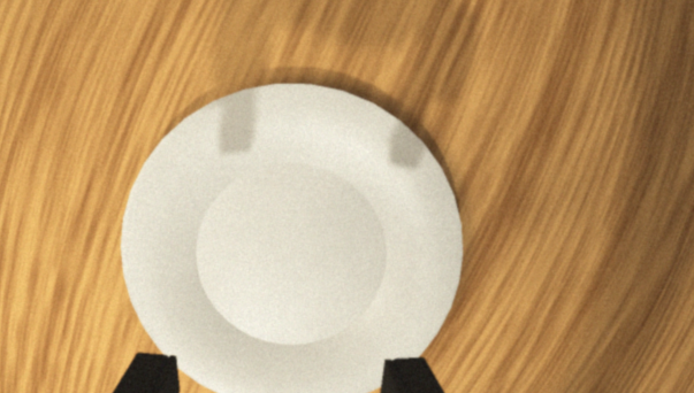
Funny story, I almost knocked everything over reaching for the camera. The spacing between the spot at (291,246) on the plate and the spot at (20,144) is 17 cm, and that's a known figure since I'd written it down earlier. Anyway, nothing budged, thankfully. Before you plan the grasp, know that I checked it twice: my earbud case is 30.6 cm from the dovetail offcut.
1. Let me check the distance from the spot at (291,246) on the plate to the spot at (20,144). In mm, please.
170 millimeters
